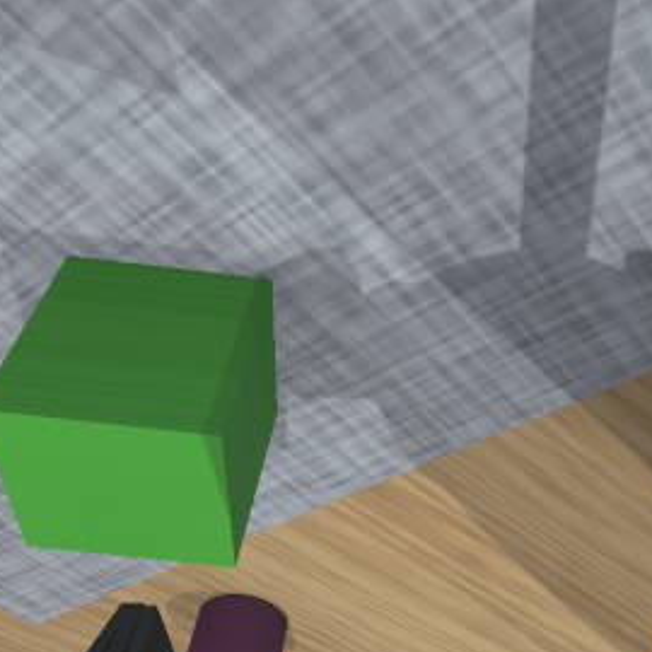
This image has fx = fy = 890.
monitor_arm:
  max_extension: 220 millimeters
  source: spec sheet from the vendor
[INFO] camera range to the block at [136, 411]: 202 millimeters
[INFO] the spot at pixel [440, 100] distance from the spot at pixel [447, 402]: 98 millimeters
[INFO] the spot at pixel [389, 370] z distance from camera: 251 millimeters
